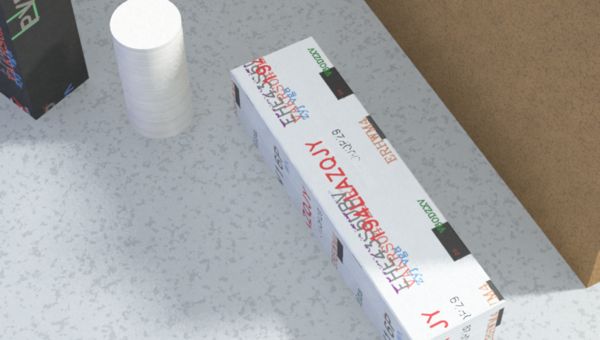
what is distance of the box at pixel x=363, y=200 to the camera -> Approx. 59.5 centimeters
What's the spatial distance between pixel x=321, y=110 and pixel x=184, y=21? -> Approx. 12.4 centimeters
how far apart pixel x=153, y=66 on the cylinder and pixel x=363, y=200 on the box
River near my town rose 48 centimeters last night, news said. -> Approx. 12.1 centimeters
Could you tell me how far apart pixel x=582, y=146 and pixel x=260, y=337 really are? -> Approx. 17.2 centimeters
